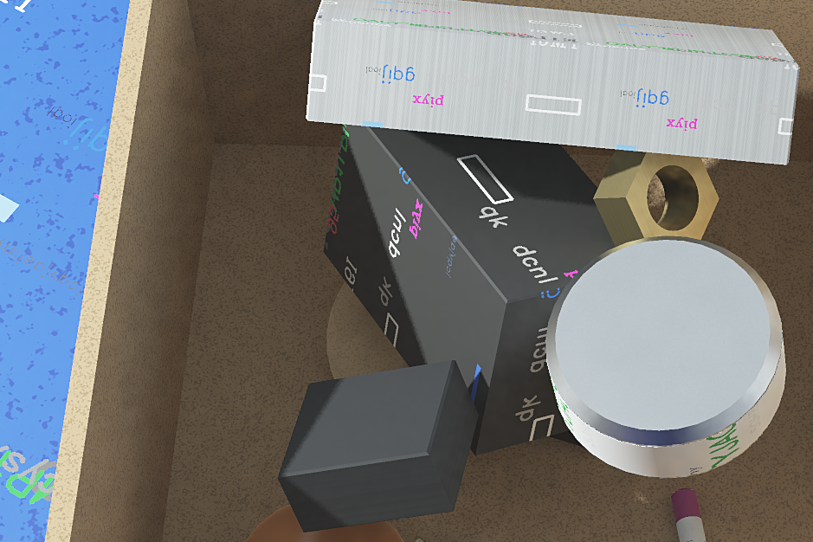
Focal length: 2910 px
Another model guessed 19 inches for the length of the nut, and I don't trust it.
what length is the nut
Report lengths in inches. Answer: ~1.8 inches
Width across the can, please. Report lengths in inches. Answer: ~3.3 inches
